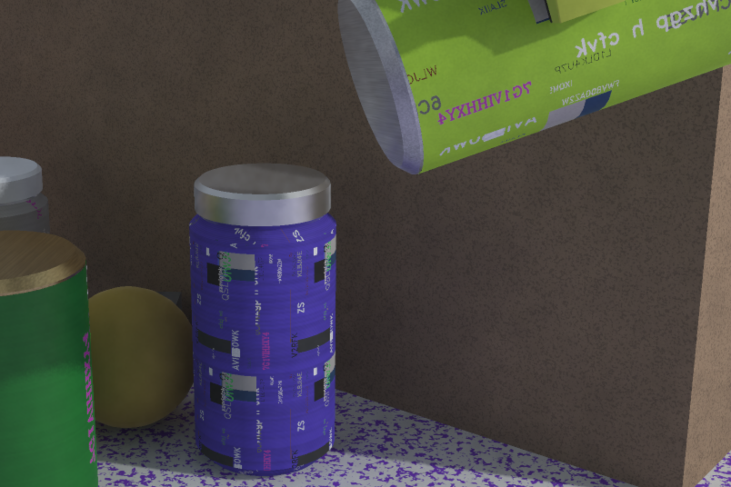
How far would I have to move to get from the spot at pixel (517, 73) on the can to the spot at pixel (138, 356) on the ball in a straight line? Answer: Approx. 24.8 cm.
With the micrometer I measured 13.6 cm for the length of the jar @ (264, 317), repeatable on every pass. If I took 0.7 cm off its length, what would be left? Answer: 12.9 cm.
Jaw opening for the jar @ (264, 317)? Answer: Approx. 6.2 cm.
